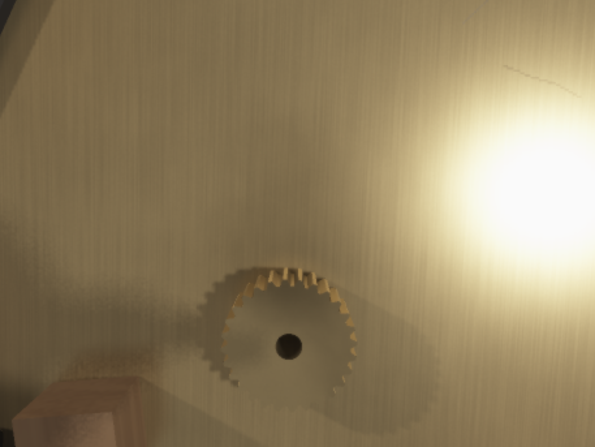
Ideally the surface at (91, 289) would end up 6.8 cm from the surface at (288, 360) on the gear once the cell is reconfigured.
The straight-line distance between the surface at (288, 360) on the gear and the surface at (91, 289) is 7 cm.
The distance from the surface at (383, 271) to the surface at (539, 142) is 6.3 cm.
